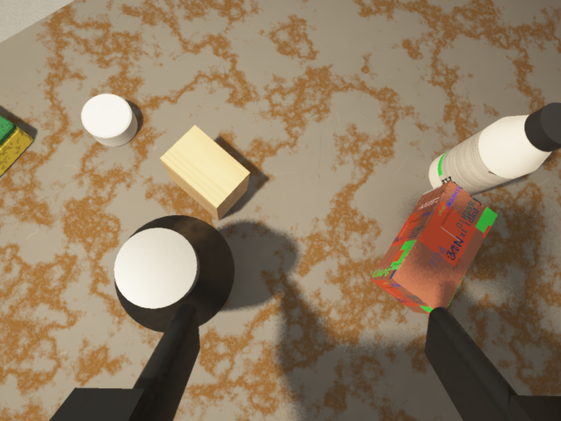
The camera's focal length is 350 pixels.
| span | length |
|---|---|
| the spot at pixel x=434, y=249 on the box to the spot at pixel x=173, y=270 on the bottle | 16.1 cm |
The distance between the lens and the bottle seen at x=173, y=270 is 9.8 cm.
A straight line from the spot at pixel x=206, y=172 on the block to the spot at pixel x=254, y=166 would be 5.1 cm long.
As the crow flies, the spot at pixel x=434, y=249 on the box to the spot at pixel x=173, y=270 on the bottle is 16.1 cm.
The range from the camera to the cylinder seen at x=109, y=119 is 21.1 cm.
